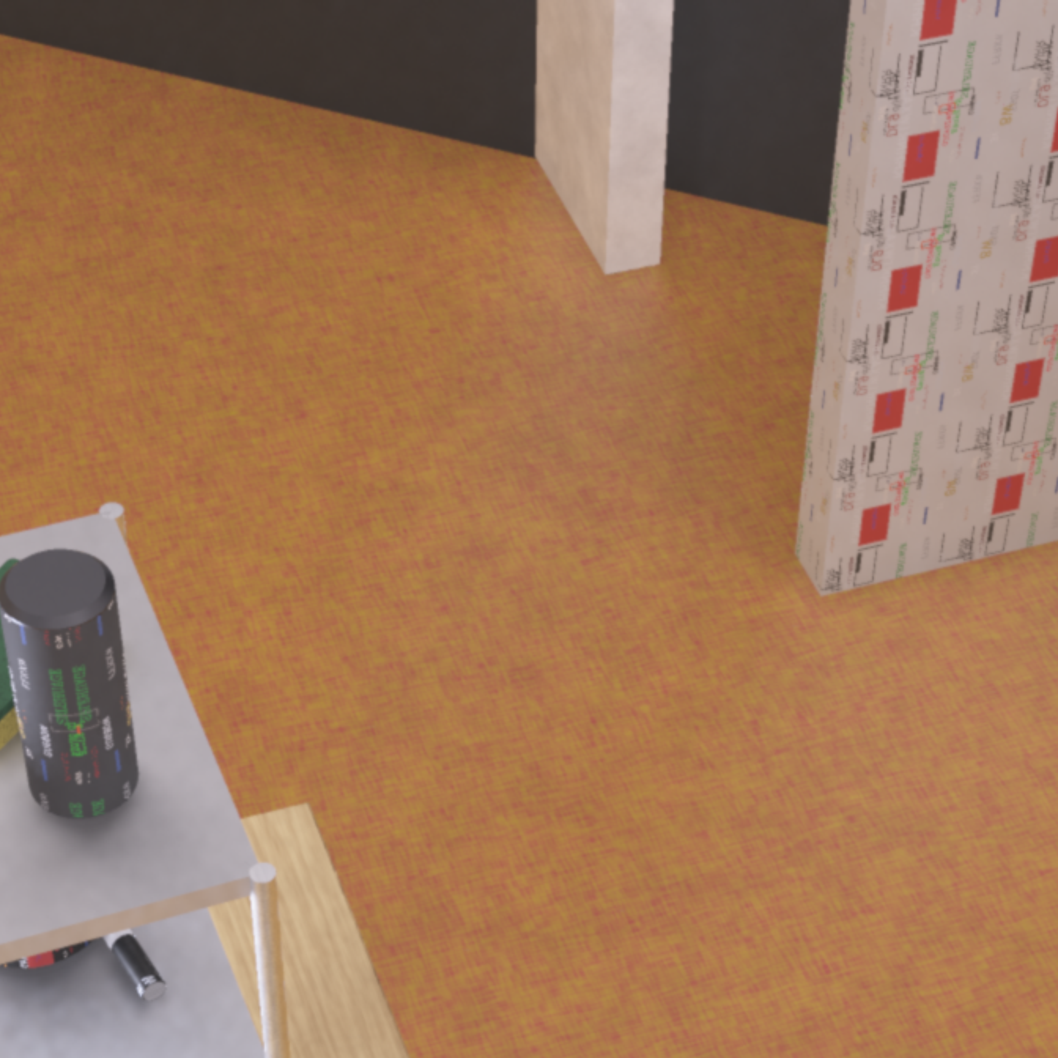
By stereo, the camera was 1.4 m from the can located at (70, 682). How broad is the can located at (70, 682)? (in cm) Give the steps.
Depth = 140.0 cm (as stated)
Edge pixels: (12, 691), (126, 675)
Apparent span = sqrt((126 - 12)^2 + (691 - 675)^2) = 115 px
Focal length: about 2930 px
Actual span = depth * apparent span / focal length = 140.0 * 115 / 2930 = 5.5 cm
